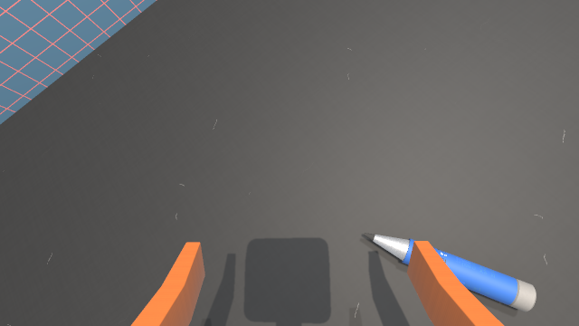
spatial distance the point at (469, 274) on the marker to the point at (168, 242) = 0.217 m
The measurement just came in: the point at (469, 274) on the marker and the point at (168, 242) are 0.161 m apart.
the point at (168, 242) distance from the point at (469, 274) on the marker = 0.161 m
